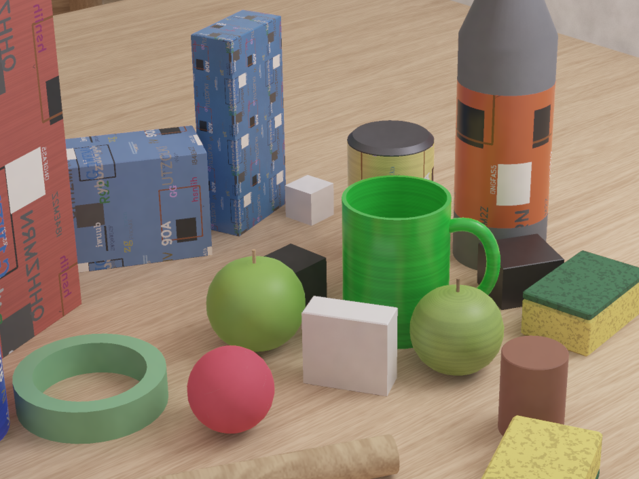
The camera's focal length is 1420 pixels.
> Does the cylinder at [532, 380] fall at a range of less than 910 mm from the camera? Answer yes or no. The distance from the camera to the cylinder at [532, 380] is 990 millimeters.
no
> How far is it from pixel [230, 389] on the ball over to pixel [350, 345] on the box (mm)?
roughly 112 mm
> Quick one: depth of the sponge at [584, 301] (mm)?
roughly 1124 mm
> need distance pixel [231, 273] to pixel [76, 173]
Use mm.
roughly 200 mm
